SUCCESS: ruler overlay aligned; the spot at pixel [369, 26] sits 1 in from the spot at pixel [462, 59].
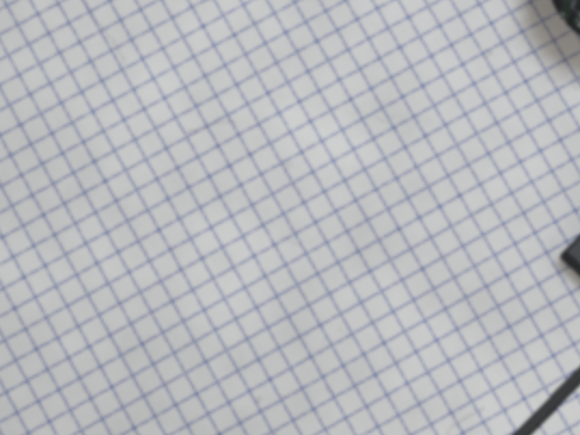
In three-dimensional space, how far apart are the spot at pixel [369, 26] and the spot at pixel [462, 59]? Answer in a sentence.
As the crow flies, the spot at pixel [369, 26] to the spot at pixel [462, 59] is 1 in.
